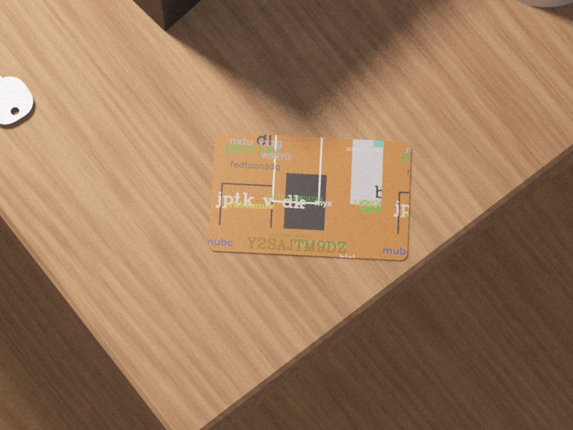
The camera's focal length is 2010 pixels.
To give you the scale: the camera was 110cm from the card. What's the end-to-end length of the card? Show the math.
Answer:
Depth = 110.0 cm, as given
Edge pixels: (211, 191), (408, 201)
Size in pixels = √((408 − 211)² + (201 − 191)²) = 197 px
Physical size = depth × size in pixels / focal length = 110.0 × 197 / 2010 = 10.8 cm
